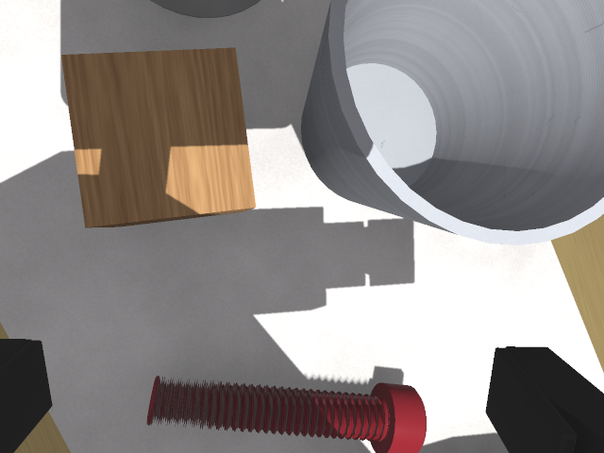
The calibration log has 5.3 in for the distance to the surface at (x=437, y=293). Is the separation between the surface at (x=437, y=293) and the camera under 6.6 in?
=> Yes
